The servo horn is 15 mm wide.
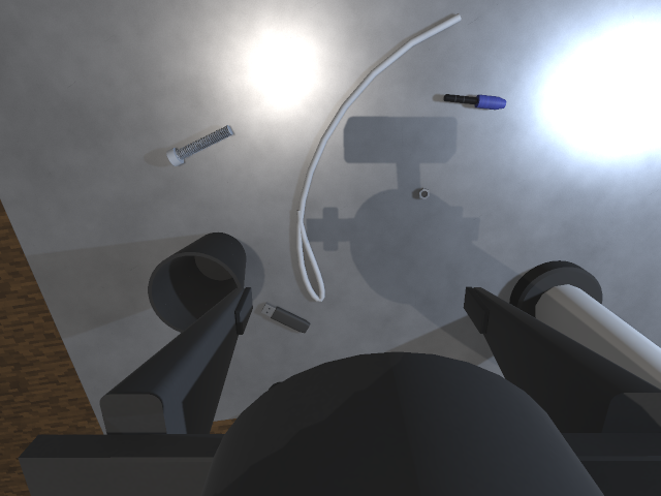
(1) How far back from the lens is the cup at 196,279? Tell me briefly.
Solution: 402 mm, roughly.
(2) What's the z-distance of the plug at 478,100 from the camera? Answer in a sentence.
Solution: Its depth is about 359 mm.
